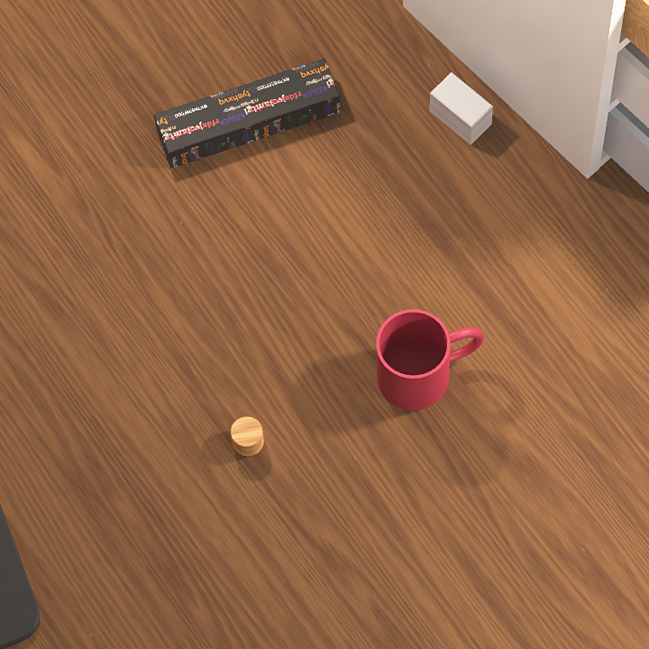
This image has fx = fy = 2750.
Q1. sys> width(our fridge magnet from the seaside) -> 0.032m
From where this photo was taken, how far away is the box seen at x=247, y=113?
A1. 2.74m.

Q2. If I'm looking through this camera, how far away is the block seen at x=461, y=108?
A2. 2.74m.

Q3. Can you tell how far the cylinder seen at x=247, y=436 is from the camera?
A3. 2.63m.

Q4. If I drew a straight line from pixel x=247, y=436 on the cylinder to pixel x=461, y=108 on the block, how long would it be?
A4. 0.4m.

